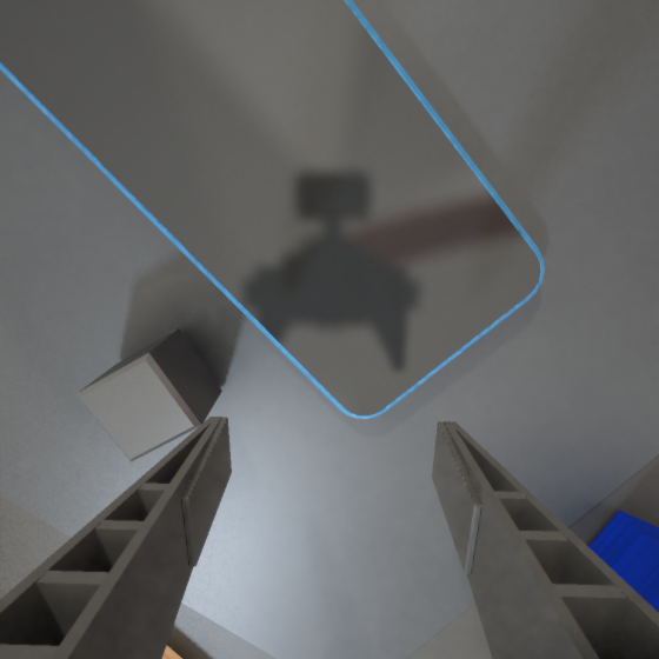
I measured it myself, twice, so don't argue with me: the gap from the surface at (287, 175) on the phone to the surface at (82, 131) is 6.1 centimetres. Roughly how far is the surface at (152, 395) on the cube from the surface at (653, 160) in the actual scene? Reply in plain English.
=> Between the surface at (152, 395) on the cube and the surface at (653, 160), the distance is 17.3 centimetres.
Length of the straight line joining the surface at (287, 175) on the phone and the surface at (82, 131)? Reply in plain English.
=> The surface at (287, 175) on the phone and the surface at (82, 131) are 6.1 centimetres apart.
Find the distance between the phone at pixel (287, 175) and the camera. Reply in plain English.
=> The scene depth at the phone at pixel (287, 175) is 12.4 centimetres.
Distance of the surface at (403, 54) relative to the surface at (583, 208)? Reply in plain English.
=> As the crow flies, the surface at (583, 208) to the surface at (403, 54) is 7.5 centimetres.
